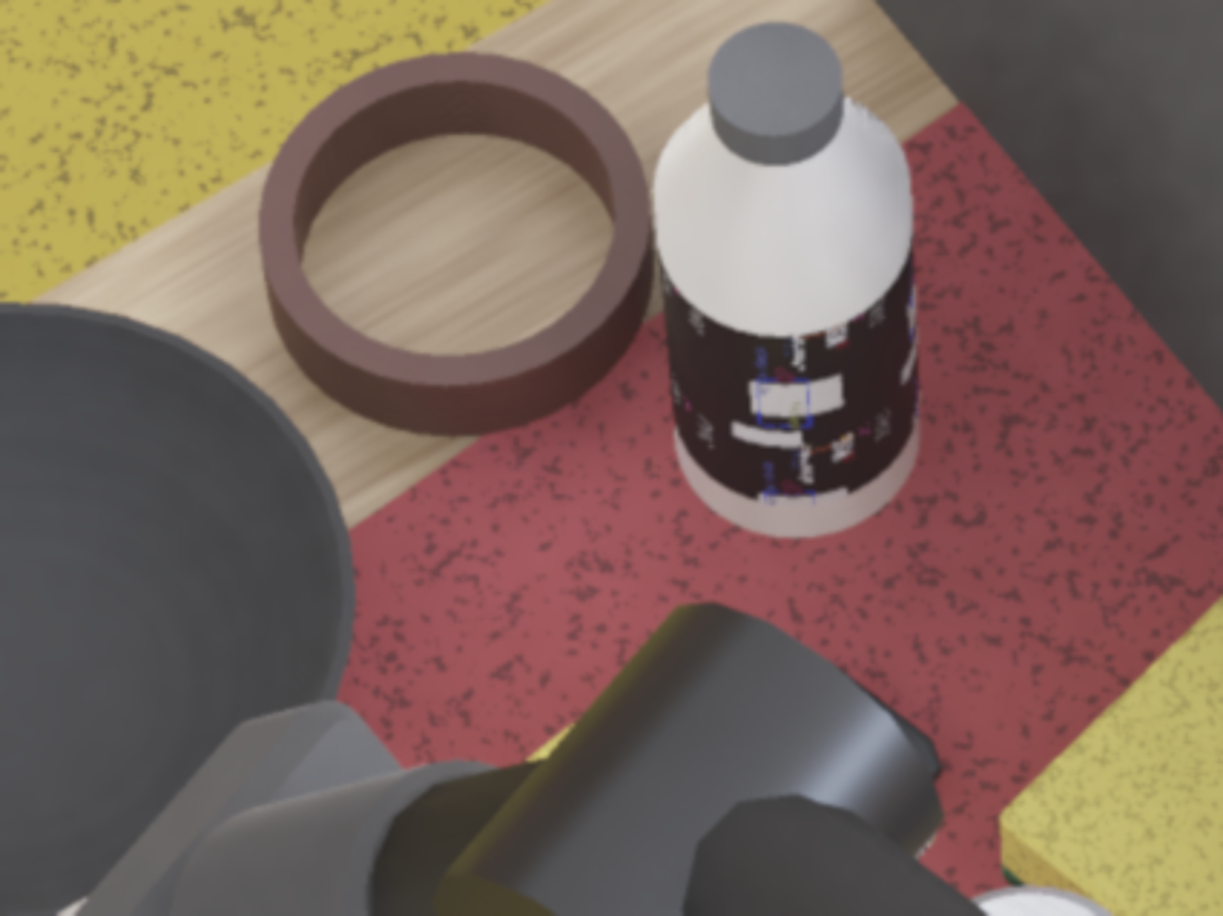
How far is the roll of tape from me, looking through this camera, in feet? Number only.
7.1
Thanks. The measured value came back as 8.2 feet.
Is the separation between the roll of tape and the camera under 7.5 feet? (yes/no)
No
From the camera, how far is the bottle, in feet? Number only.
7.7
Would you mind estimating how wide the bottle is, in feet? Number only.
0.2
